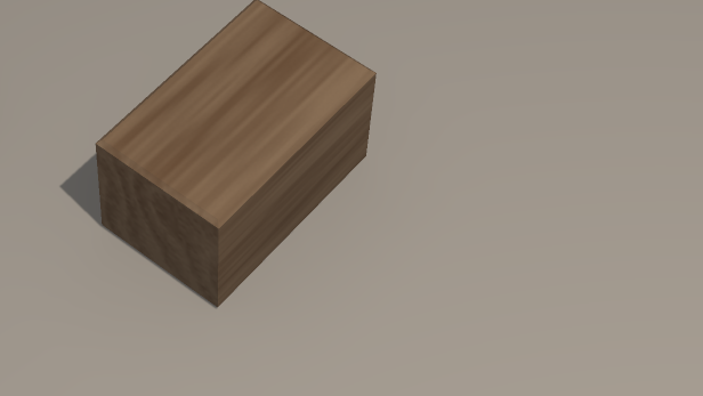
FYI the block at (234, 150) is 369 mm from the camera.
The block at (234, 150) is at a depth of 369 mm.
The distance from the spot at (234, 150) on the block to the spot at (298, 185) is 21 mm.
